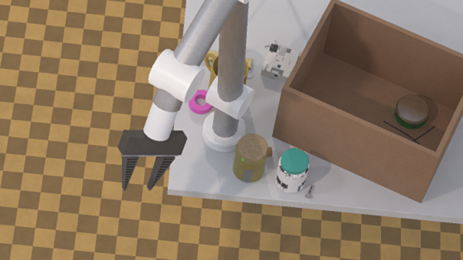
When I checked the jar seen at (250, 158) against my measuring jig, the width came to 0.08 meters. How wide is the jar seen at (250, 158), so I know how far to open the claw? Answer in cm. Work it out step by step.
Physical size = 8.0 cm (your figure)
There's nothing to calculate: the width is 8.0 cm.
